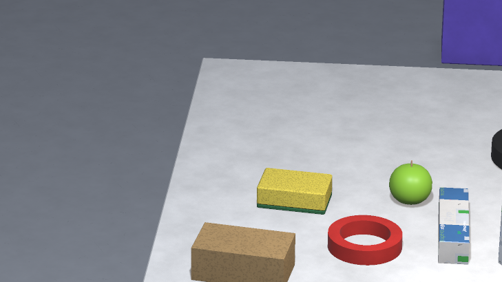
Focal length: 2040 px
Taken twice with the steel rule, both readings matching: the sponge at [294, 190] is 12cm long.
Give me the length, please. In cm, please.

12

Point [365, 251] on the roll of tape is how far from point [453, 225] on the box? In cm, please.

15

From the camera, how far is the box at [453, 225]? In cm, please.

314

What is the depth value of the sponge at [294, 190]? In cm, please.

324

